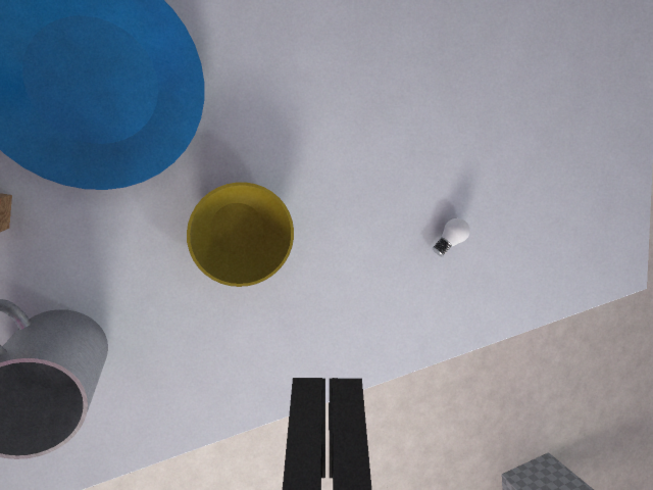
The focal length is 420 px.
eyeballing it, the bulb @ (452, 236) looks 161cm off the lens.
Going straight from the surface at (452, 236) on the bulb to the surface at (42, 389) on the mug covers 45cm.
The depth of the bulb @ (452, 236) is 50cm.
